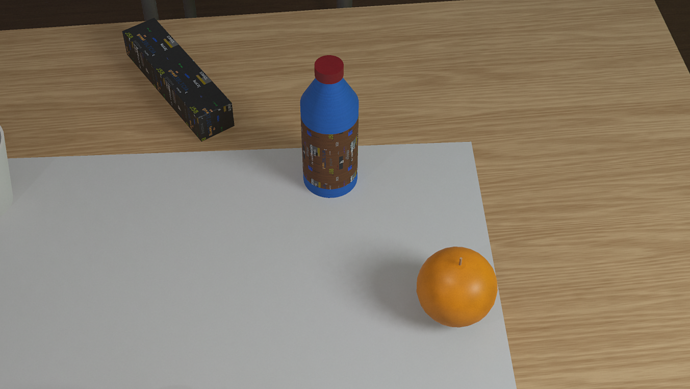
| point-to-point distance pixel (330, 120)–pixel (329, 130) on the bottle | 15 mm |
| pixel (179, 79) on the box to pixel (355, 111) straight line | 262 mm |
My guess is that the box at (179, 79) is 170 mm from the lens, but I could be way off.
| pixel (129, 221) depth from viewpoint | 1127 mm |
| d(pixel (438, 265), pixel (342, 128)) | 181 mm |
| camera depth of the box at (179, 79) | 1220 mm |
